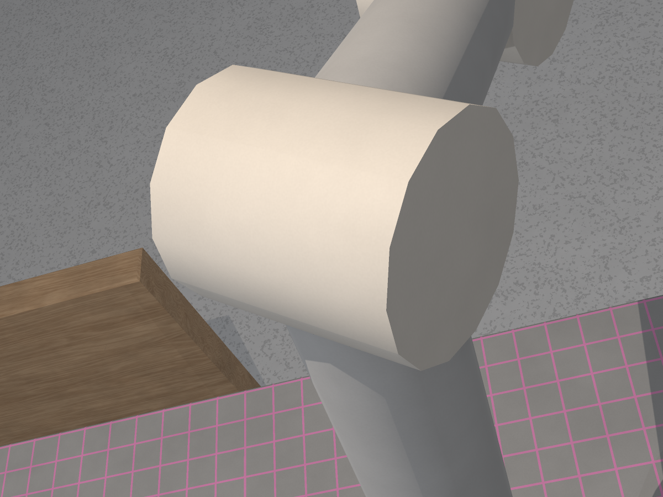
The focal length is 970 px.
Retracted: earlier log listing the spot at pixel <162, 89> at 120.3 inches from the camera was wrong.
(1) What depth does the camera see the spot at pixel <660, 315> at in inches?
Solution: 29.5 inches.
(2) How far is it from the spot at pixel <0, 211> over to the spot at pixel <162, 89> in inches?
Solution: 21.8 inches.
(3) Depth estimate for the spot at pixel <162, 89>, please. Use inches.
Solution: 105.8 inches.
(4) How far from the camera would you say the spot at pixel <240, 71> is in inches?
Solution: 12.8 inches.
